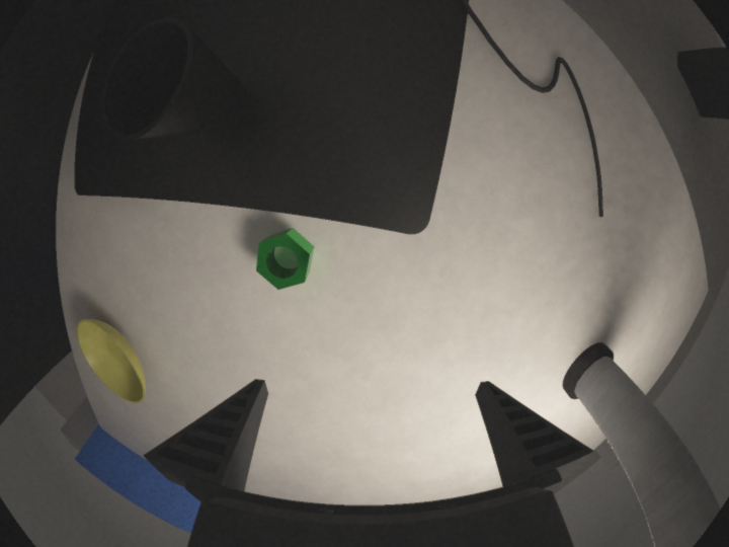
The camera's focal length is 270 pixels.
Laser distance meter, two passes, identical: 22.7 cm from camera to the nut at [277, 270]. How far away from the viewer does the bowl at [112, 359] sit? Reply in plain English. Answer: The camera is 28.4 cm from the bowl at [112, 359].
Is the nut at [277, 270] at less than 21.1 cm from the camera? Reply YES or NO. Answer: NO
